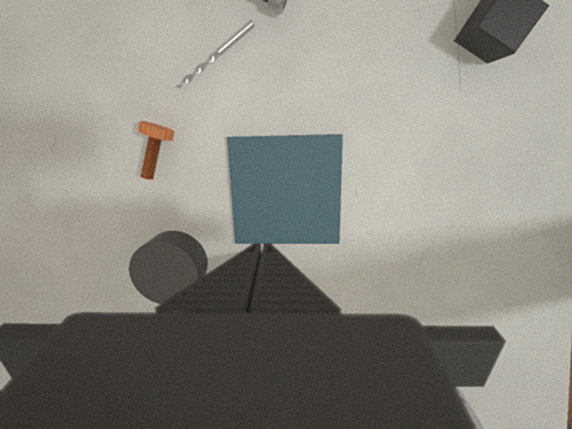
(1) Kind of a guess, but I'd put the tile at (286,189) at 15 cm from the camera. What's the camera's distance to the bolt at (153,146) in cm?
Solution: 21.4
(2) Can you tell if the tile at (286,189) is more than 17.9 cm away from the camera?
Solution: yes
